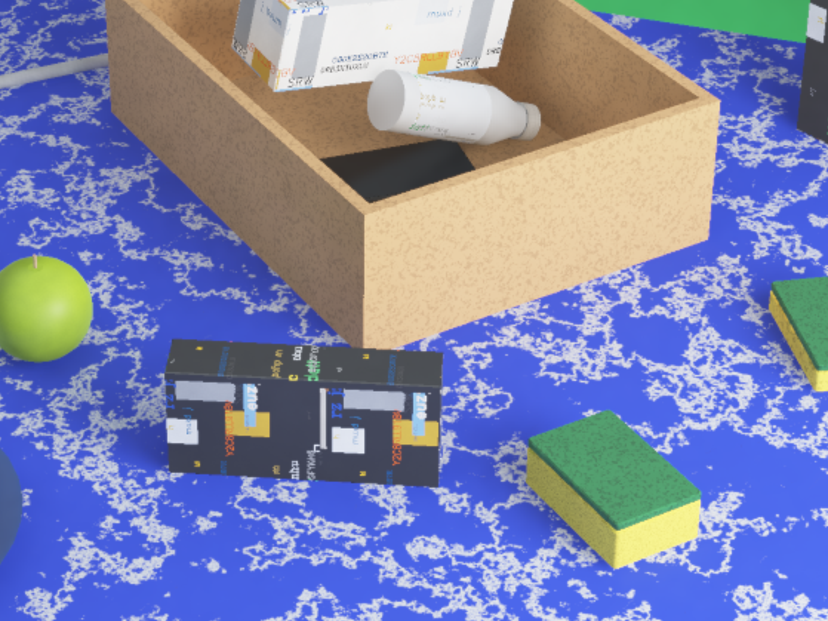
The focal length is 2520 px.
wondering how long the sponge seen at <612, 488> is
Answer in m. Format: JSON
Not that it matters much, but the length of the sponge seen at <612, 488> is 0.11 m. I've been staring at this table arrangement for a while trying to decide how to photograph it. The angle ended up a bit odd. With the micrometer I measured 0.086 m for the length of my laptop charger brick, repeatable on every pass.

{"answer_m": 0.11}

